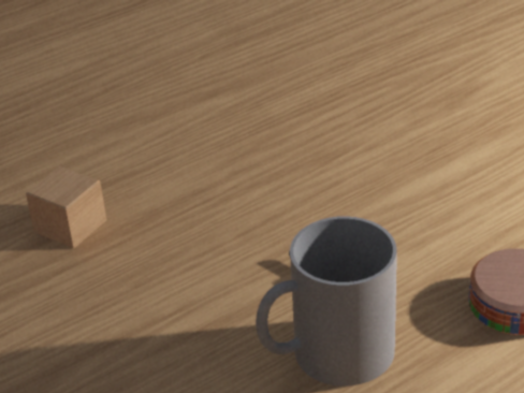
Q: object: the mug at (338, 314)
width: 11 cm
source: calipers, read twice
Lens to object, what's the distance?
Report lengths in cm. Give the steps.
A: Real size = 11.0 cm (from the question)
Edges: (262, 299), (396, 302)
Size in pixels = √((396 − 262)² + (302 − 299)²) = 134 px
Focal length ≈ 1260 px
Depth = focal length × real size ÷ size in pixels = 1260 × 11.0 ÷ 134 = 103.4 cm
